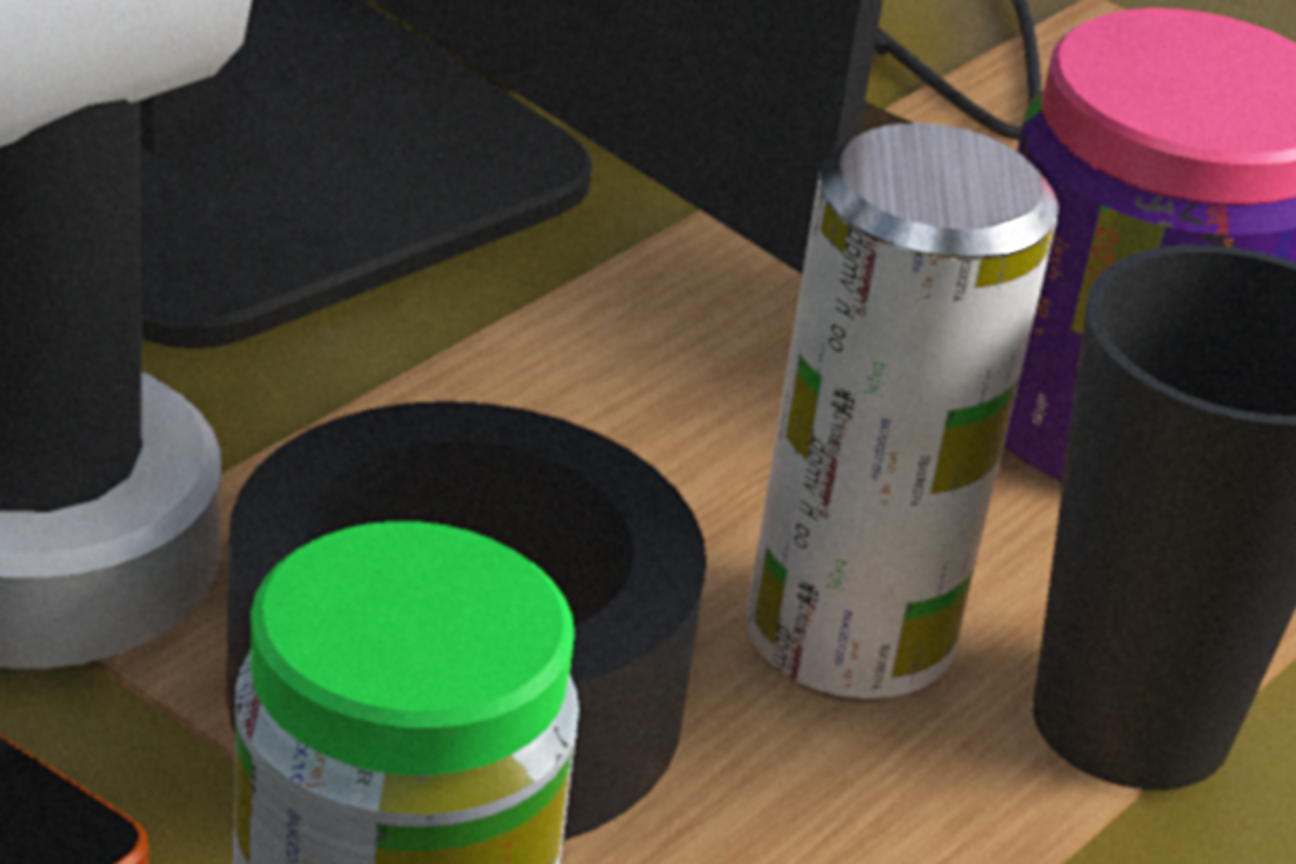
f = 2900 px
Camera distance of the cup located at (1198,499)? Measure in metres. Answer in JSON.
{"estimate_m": 0.632}

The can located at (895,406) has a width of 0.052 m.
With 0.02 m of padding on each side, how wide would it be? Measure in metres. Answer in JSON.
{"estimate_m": 0.092}

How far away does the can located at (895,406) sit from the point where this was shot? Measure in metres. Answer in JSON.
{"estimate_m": 0.654}

